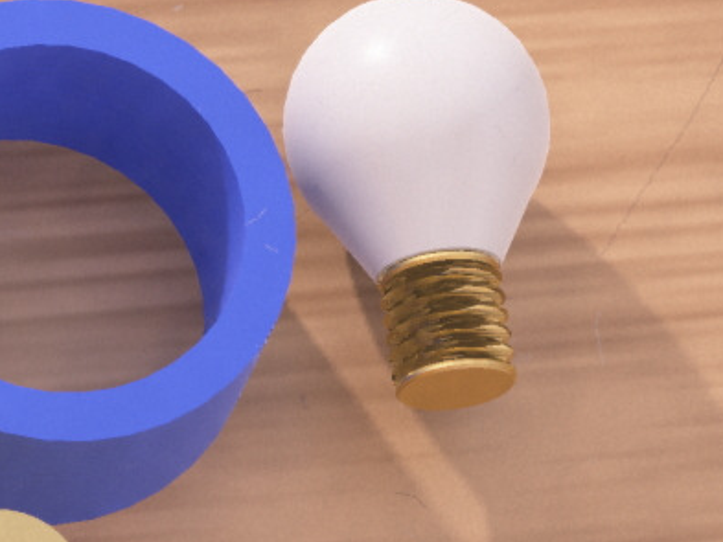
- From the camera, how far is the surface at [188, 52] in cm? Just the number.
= 128
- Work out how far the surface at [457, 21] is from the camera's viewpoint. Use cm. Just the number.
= 129
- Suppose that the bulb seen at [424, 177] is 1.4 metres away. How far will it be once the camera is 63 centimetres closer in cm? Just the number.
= 77
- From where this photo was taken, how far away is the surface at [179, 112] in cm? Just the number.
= 140
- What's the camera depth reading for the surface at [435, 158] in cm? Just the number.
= 140
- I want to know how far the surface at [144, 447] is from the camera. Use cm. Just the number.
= 137
